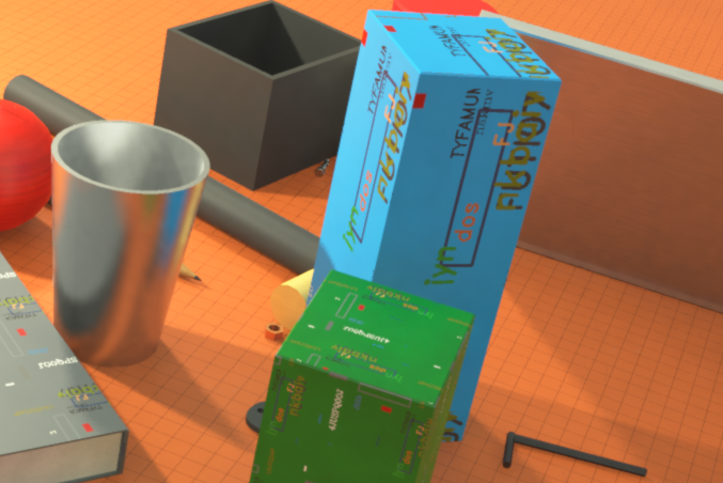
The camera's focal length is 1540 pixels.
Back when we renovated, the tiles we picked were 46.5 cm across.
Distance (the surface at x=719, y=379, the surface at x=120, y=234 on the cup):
37.1 cm
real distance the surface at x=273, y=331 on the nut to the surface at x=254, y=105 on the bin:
18.7 cm
